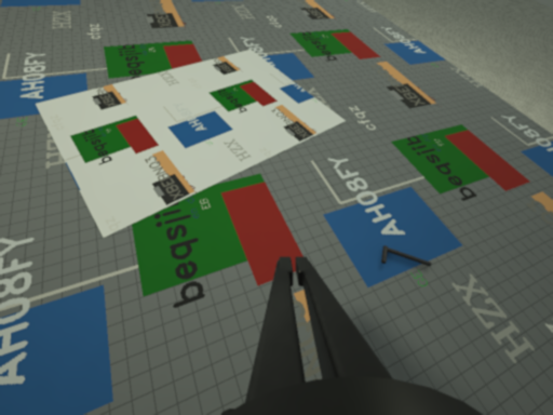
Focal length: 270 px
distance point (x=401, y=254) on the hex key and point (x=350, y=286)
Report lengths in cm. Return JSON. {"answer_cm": 5.8}
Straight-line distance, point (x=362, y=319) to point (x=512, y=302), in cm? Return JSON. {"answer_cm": 13.4}
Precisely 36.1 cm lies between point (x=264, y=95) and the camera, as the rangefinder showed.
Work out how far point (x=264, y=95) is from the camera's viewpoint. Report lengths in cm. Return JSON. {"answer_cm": 36.1}
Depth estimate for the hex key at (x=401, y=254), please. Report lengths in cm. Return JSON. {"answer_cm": 23.7}
